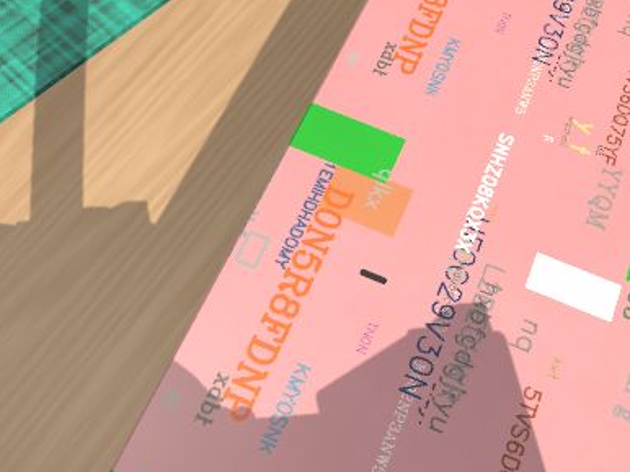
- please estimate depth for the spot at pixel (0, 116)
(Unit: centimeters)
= 28.6
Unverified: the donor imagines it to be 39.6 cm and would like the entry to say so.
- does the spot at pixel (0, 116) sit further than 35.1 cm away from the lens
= no
